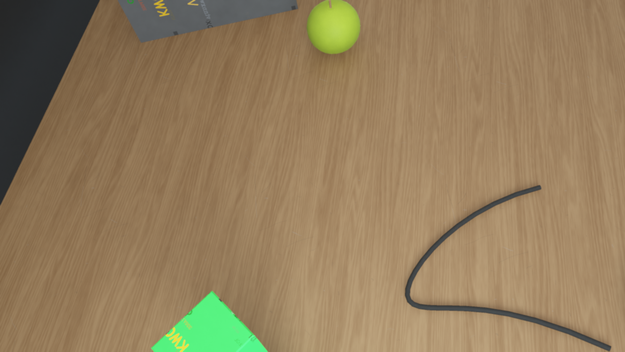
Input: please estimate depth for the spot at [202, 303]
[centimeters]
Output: 33 cm
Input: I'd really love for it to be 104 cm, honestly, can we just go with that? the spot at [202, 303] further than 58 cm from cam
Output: no
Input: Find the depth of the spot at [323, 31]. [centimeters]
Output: 63 cm
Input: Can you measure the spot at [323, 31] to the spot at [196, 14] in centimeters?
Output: 18 cm
